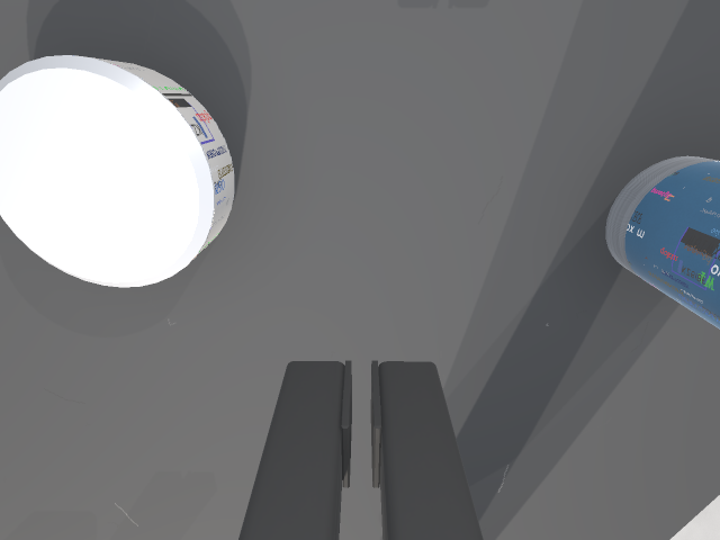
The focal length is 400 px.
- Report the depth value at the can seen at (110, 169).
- 0.142 m
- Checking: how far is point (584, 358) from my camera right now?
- 0.216 m
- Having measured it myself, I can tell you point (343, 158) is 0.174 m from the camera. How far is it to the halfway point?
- 0.087 m
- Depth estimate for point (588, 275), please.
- 0.196 m
